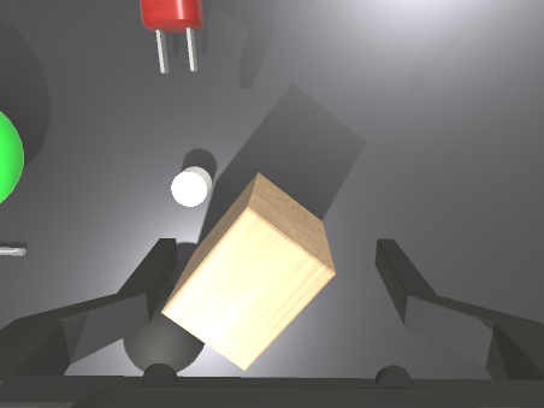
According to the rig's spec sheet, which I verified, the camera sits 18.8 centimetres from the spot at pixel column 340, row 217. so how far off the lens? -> I'll go with the given 18.8 centimetres.
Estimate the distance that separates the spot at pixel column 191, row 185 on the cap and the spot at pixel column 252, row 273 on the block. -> I get 5.7 centimetres.
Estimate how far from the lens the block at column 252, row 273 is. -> That's 13.8 centimetres.
